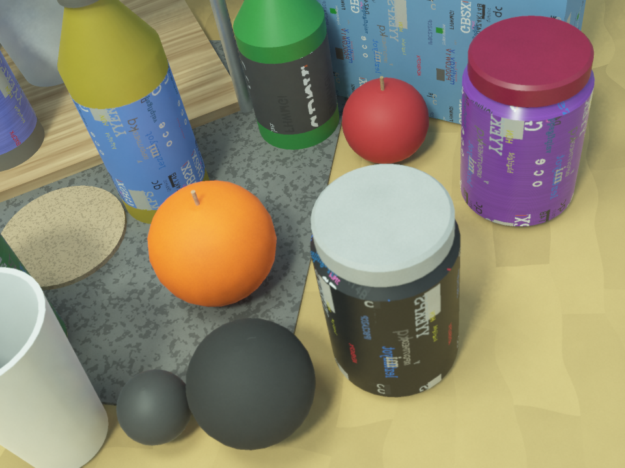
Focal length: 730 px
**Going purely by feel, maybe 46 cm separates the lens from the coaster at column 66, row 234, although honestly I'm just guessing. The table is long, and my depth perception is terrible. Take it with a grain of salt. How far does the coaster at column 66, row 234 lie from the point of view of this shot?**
50.8 cm

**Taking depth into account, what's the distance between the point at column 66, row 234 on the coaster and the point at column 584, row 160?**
35.8 cm

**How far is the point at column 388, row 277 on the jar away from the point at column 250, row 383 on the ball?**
8.6 cm

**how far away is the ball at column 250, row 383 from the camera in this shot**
34.6 cm

